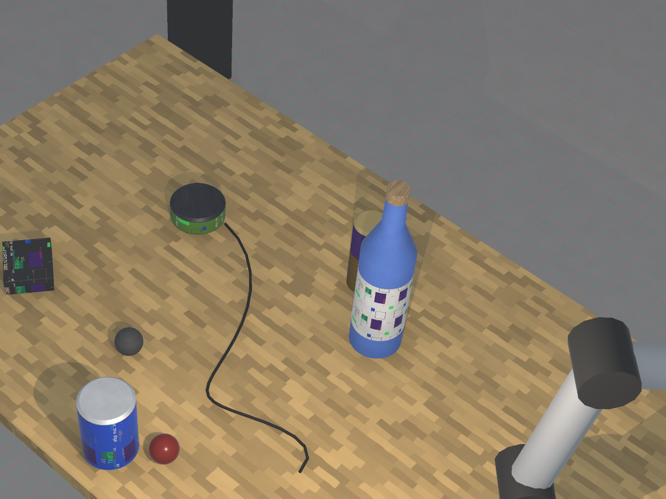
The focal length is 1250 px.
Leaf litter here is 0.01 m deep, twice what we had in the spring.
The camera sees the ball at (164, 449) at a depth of 1.6 m.
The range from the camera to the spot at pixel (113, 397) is 1.56 m.
